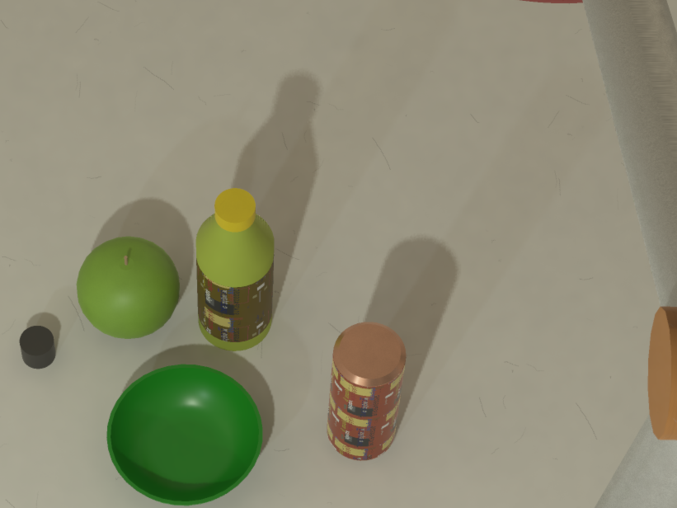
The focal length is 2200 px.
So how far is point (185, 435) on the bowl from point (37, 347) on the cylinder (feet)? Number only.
0.4
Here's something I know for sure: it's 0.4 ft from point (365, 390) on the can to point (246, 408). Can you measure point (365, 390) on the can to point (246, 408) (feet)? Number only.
0.4
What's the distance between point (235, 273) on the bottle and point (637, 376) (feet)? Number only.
1
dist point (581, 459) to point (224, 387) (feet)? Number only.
0.8
